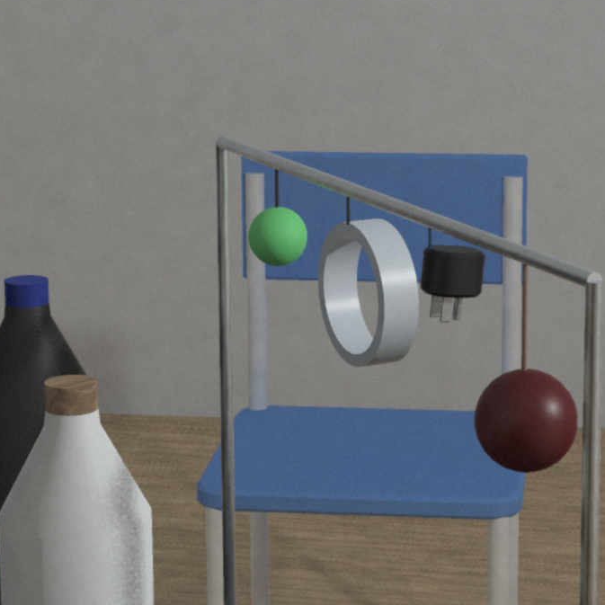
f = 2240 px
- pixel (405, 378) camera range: 4.9 metres
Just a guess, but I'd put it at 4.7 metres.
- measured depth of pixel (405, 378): 4.9 metres
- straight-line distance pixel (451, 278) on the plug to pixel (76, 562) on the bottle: 0.3 metres
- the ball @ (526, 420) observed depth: 1.2 metres
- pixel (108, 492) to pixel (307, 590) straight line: 2.7 metres
